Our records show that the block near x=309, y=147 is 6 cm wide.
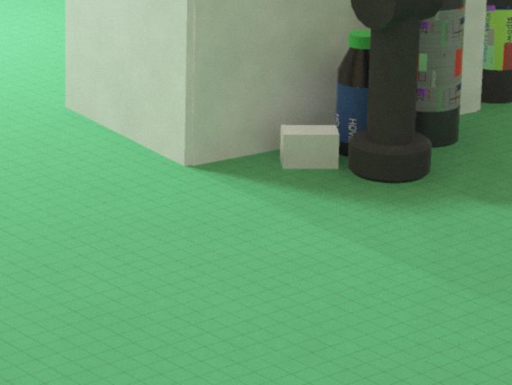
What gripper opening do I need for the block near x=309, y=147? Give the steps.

Physical span = 6.0 cm, as given
Answer: 6.0 cm
